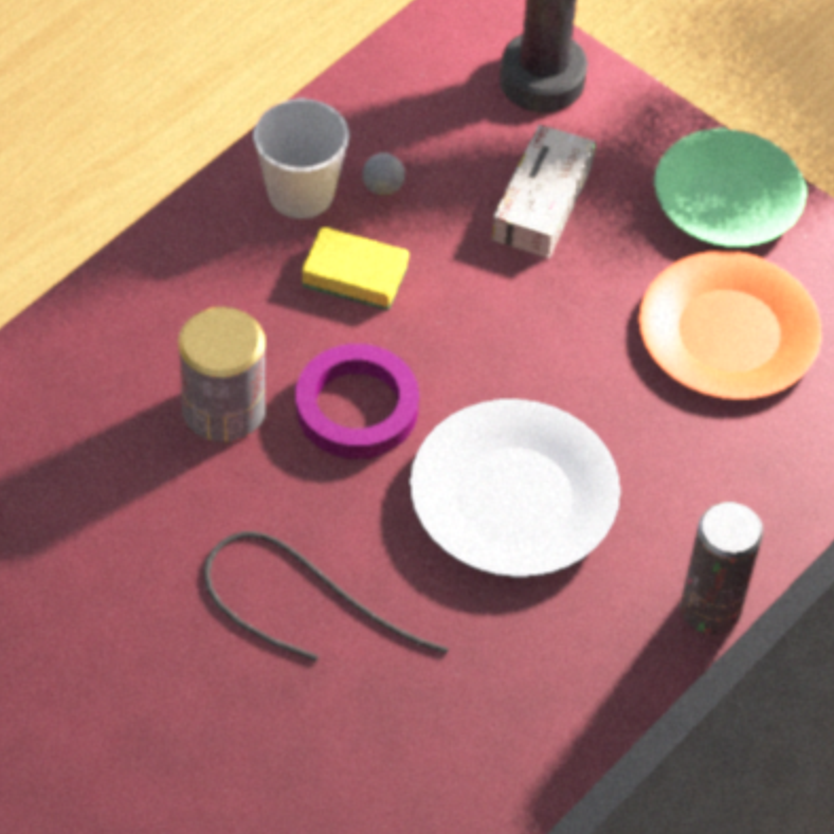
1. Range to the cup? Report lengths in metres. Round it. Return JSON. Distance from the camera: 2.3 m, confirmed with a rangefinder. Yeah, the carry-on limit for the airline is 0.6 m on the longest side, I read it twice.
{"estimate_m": 2.3}
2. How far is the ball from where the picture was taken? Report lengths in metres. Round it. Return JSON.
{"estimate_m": 2.3}
